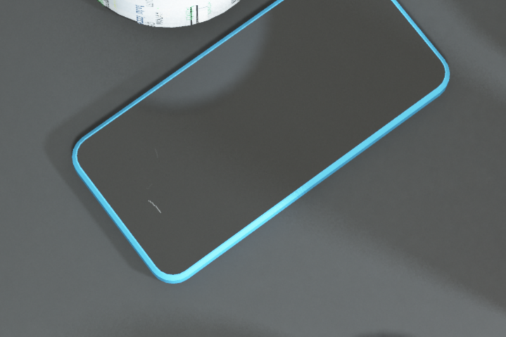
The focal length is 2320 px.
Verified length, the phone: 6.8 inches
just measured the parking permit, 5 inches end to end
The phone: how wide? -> approx. 3.3 inches
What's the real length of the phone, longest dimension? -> 6.8 inches
